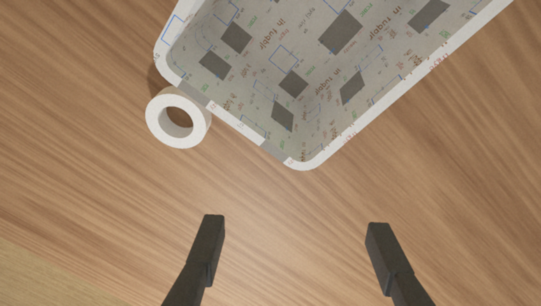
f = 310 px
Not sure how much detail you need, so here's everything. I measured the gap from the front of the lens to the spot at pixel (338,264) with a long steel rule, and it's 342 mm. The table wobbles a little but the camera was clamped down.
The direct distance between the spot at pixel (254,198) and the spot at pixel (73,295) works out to 2139 mm.
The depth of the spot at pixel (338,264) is 342 mm.
